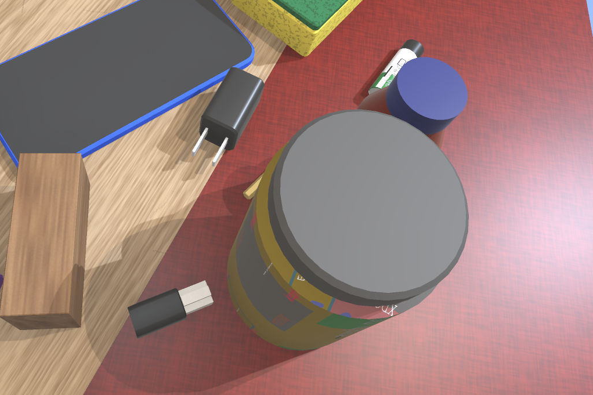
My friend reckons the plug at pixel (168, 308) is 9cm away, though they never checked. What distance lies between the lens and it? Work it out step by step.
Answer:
True span ≈ 1.6 cm
Endpoints: (164, 292), (177, 322)
Span in the image = √((177 - 164)² + (322 - 292)²) = 33 px
Focal length ≈ 560 px
Distance = focal length × true span / span in the image = 560 × 1.6 / 33 = 27.2 cm
